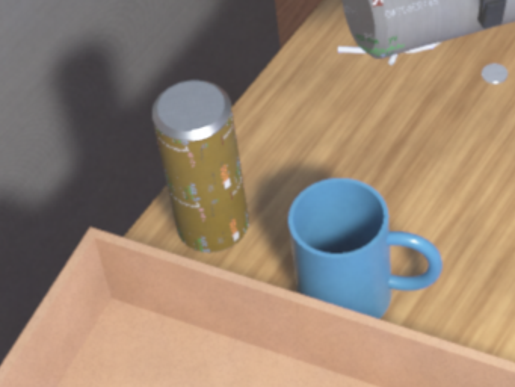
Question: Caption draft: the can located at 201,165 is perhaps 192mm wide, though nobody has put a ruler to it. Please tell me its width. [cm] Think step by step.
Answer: Distance ≈ 110.0 cm
Endpoints: (165, 173), (239, 160)
Apparent span = √((239 − 165)² + (173 − 160)²) = 75 px
Focal length ≈ 1610 px
Real span = distance × apparent span ÷ focal length = 110.0 × 75 ÷ 1610 = 5.1 cm
